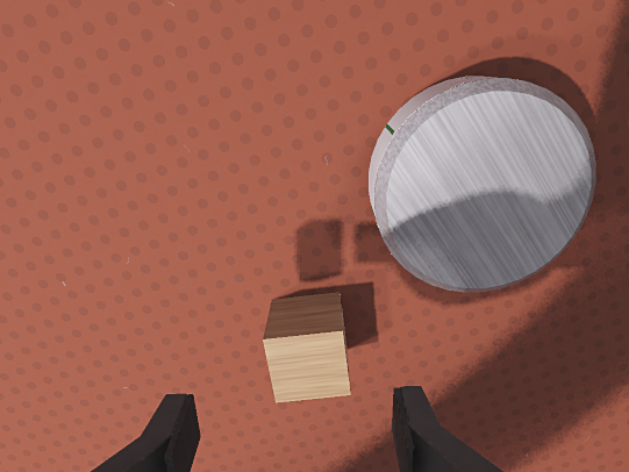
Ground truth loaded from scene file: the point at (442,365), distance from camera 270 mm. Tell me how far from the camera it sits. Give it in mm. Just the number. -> 270
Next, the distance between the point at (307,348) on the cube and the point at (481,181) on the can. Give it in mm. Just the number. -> 114
